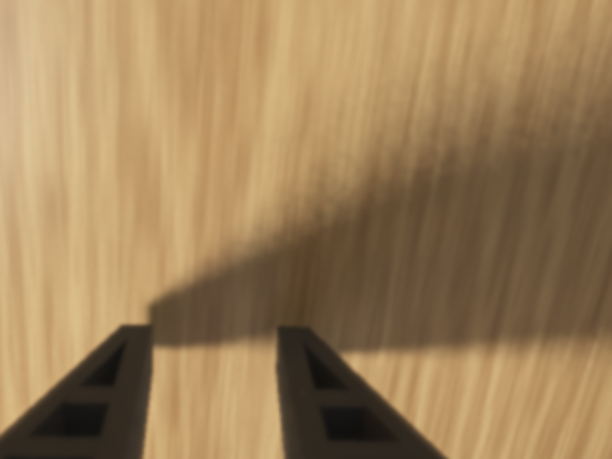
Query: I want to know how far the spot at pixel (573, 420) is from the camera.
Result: Depth: 120 mm.
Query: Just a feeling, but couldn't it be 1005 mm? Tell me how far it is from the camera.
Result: The spot at pixel (573, 420) sits about 120 mm away.
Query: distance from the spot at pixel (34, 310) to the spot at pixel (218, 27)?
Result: 51 mm
